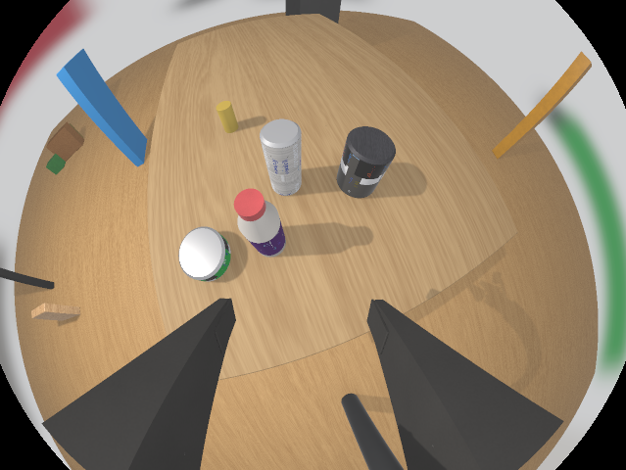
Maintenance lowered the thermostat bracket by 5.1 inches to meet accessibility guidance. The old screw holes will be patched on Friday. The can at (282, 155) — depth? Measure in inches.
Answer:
9.8 inches.
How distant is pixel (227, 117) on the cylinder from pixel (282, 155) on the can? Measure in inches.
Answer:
8.7 inches.
